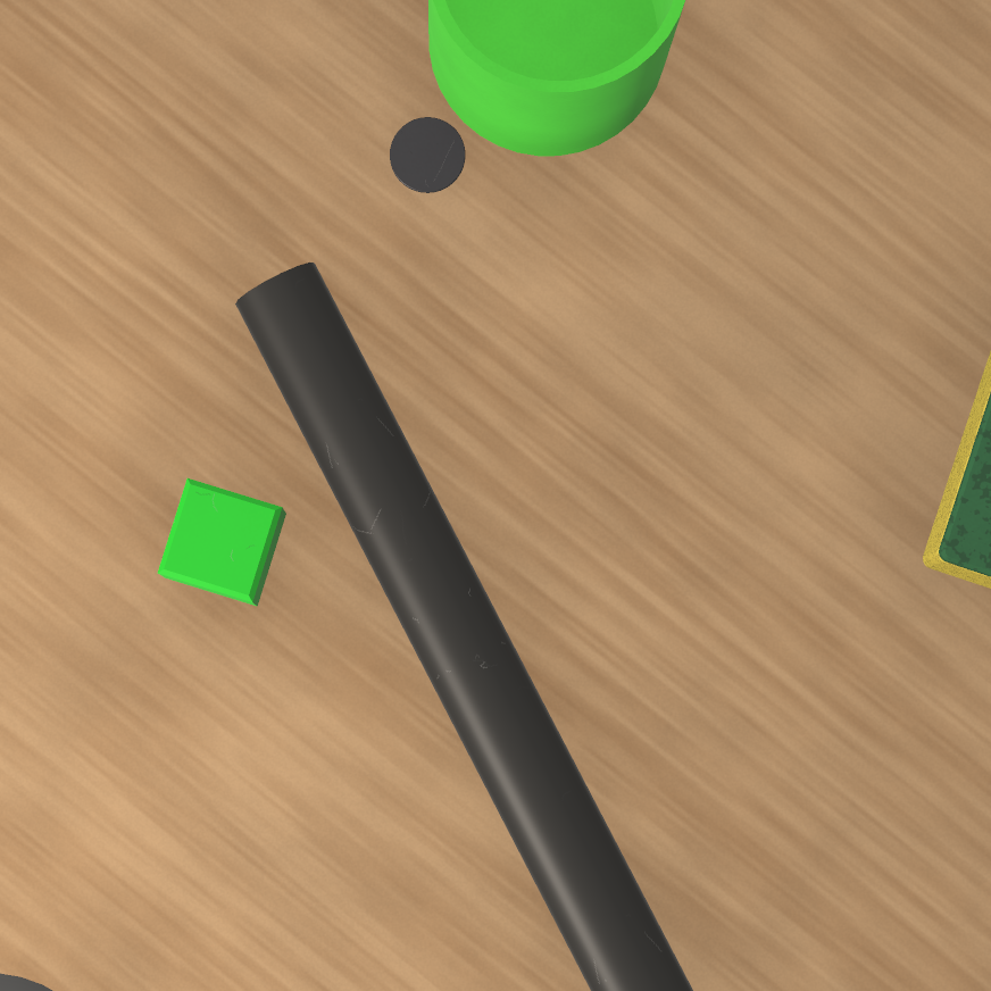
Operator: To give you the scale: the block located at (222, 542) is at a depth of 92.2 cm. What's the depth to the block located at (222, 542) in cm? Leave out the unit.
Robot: 92.2
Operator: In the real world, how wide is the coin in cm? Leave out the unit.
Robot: 2.1
